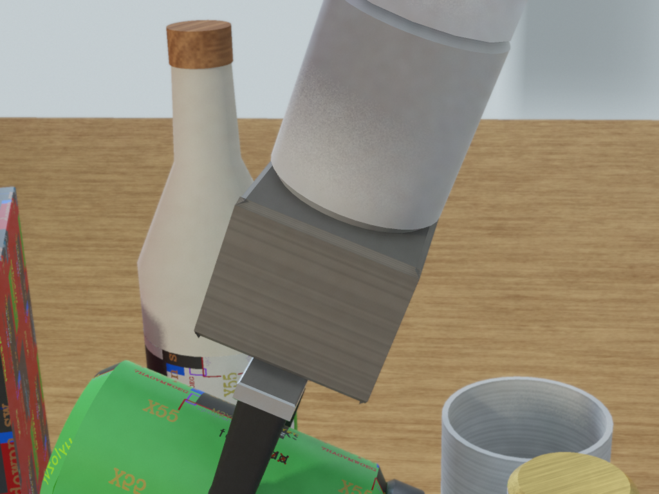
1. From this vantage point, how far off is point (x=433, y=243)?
3565 millimeters
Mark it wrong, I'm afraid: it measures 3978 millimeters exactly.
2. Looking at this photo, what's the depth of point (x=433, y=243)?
3978 millimeters
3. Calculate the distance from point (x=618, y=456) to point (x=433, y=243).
1463 millimeters
